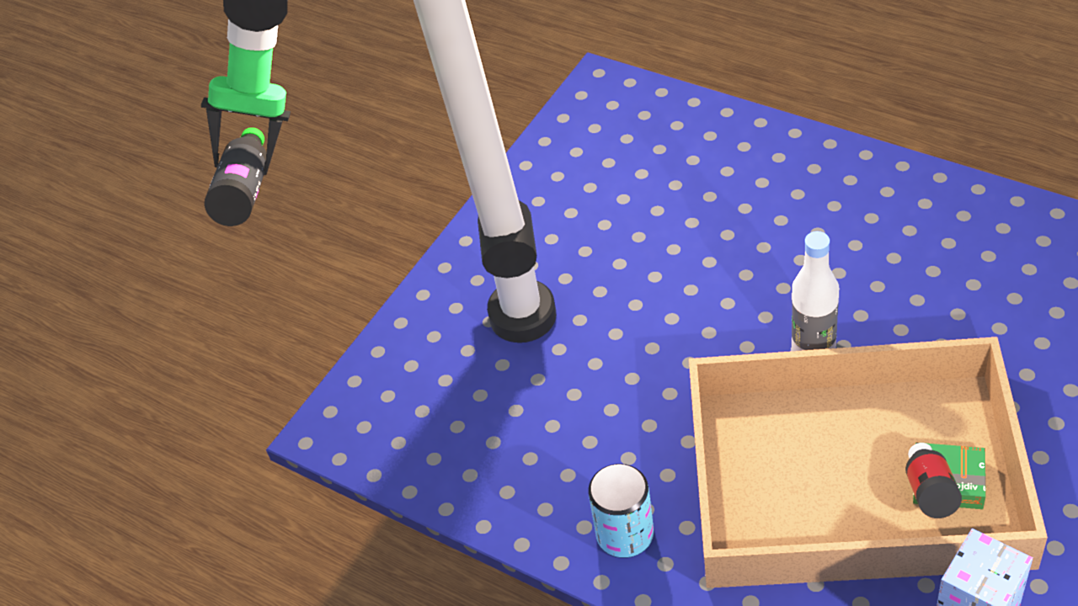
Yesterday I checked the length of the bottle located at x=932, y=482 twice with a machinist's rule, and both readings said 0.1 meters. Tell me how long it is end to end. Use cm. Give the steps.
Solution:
True span = 10.0 cm (given)
So the length is 10.0 cm.
